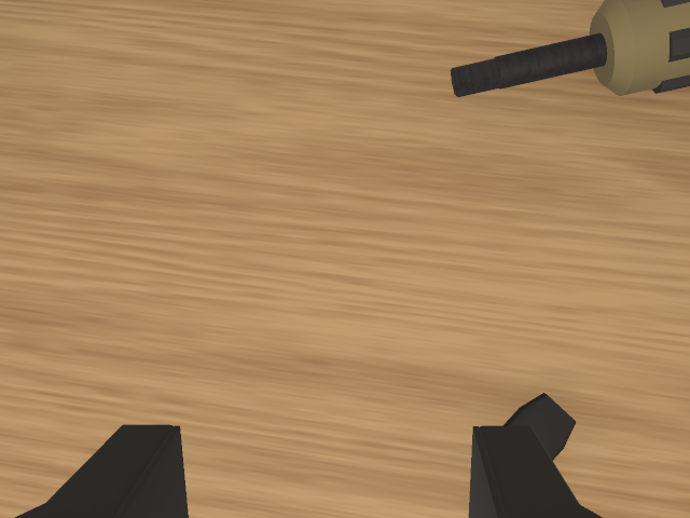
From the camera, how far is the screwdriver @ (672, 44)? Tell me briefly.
Depth: 4.5 inches.
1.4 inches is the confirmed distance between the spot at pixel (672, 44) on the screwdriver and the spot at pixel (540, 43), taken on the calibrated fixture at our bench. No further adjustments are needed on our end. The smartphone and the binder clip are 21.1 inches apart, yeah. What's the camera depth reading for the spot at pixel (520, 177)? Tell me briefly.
5.8 inches from the camera.
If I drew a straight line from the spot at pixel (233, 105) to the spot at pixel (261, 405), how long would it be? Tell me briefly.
3.1 inches
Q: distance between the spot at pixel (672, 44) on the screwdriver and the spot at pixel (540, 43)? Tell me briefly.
It comes to 1.4 inches.
